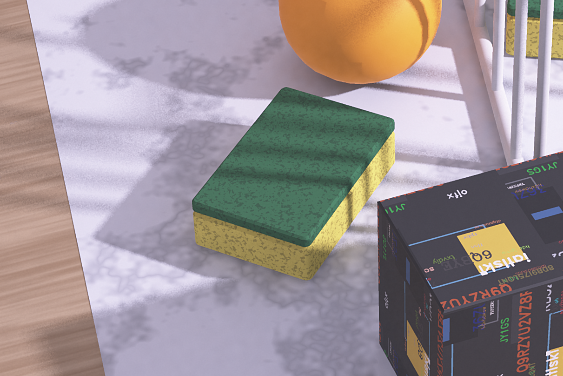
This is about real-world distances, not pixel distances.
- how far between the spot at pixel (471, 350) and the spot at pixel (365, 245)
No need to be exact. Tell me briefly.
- Approximately 5 in.
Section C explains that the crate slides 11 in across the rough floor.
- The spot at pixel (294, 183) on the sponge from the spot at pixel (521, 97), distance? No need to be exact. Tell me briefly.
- Approximately 4 in.
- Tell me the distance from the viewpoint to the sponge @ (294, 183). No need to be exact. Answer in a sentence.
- It's roughly 37 in from the lens.
